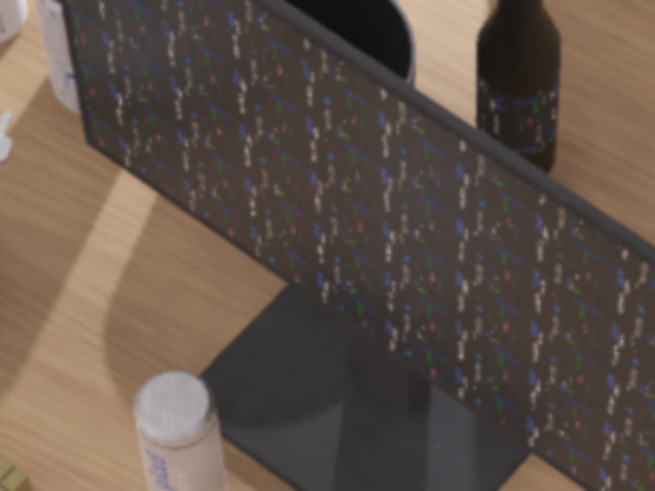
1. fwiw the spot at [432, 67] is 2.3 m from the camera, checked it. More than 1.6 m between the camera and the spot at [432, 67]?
Yes
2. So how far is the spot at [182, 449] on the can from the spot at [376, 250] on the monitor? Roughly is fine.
0.2 m
